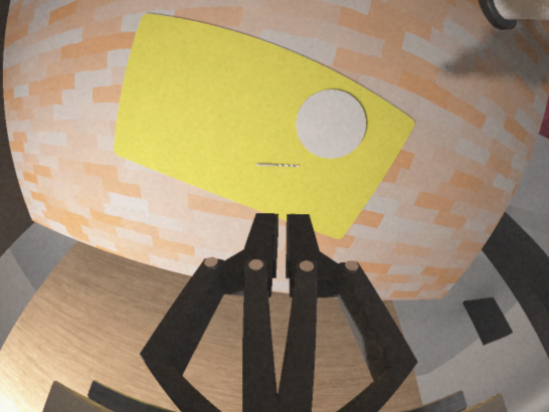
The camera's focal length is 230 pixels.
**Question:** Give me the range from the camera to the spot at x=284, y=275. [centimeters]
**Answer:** Maybe 44cm.

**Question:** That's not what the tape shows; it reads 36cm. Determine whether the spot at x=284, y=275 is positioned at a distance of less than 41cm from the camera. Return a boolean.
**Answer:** True

